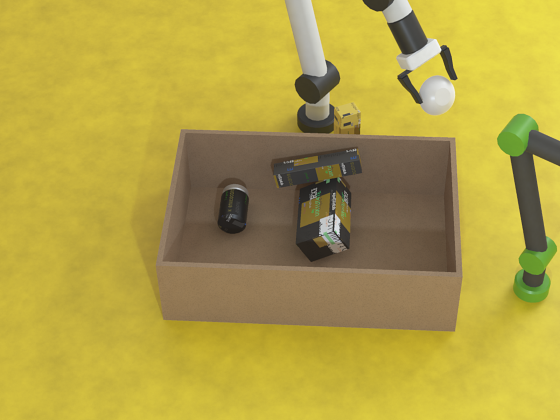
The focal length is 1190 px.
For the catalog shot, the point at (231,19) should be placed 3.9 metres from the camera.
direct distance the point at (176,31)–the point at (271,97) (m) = 0.37
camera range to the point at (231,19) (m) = 3.17
